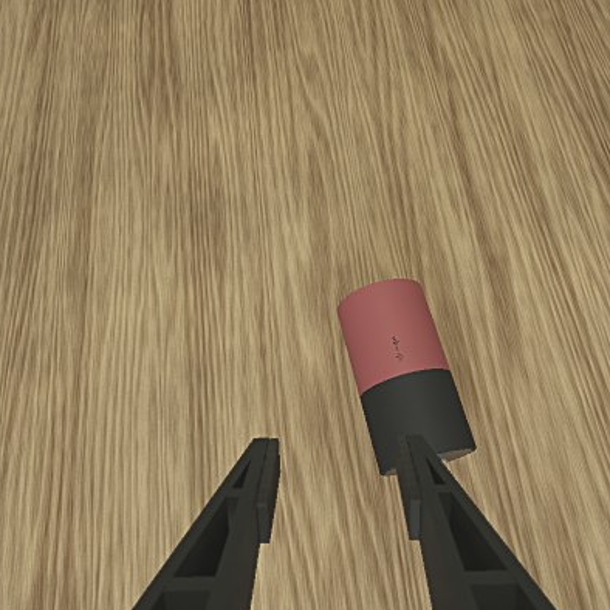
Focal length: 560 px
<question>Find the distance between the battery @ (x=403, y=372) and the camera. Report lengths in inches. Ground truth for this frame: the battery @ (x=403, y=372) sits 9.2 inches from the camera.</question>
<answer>9.2 inches</answer>
